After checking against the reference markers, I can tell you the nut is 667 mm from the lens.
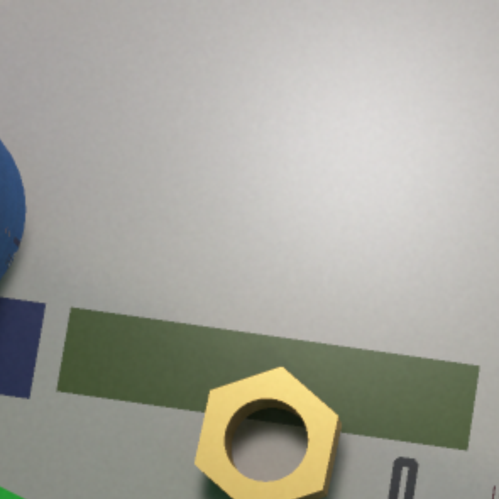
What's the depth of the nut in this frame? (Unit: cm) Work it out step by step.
Depth ≈ 66.7 cm (your figure)
There's nothing to calculate: the depth is 66.7 cm.
